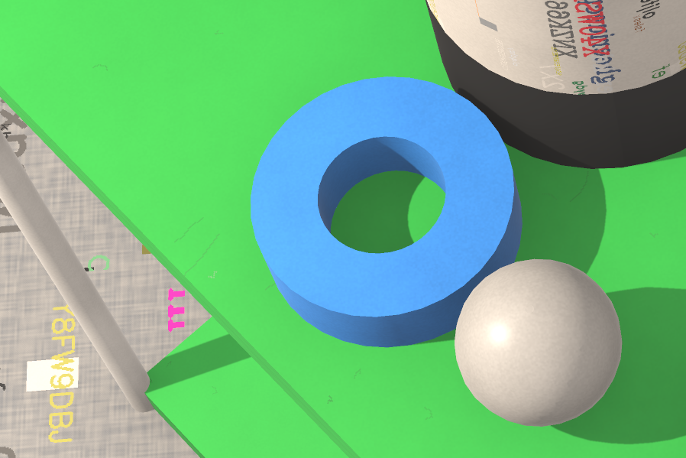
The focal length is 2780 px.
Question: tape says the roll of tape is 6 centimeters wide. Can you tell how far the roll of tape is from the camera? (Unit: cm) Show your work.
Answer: Actual size = 6.0 cm (from the question)
Edges: (267, 265), (509, 158)
Size in the image = sqrt((509 - 267)^2 + (265 - 158)^2) = 265 px
Depth = focal length * actual size / size in the image = 2780 * 6.0 / 265 = 62.9 cm
